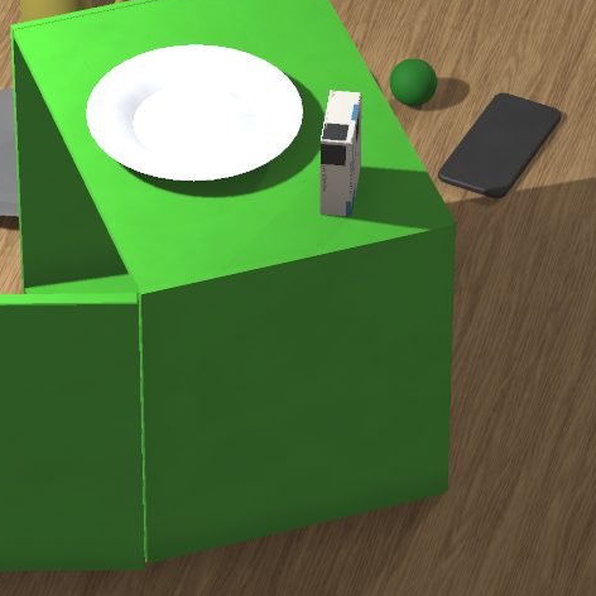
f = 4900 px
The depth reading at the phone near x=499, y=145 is 481 centimeters.
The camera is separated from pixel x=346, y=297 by 426 centimeters.
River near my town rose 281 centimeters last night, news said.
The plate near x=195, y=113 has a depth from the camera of 435 centimeters.
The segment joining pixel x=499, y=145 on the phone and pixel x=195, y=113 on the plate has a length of 55 centimeters.
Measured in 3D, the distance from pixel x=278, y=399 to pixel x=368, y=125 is 26 centimeters.
